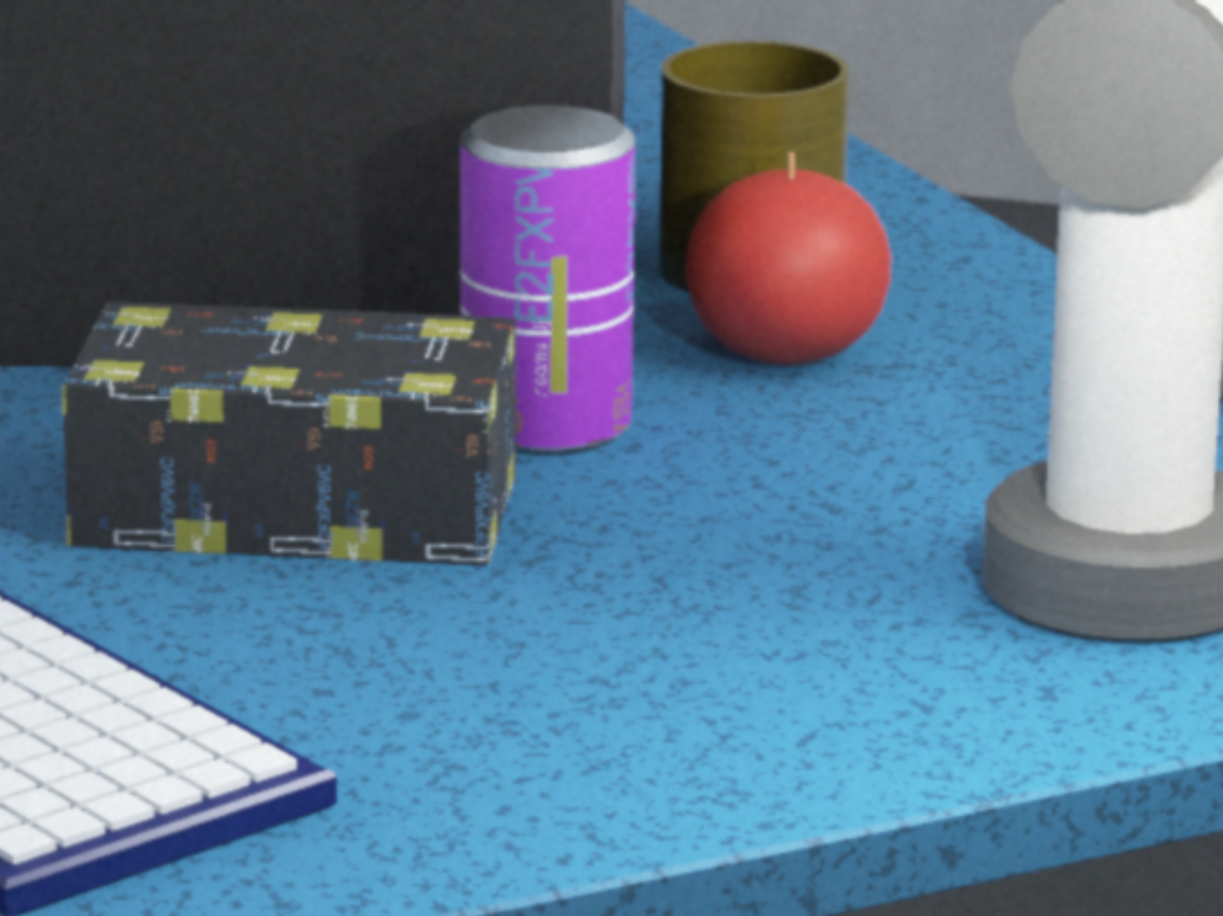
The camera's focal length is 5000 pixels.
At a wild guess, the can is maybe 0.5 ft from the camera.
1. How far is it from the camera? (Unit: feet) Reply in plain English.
Looks like 6.2 ft.
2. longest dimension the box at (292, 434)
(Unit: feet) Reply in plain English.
I make the box at (292, 434) about 0.5 ft.
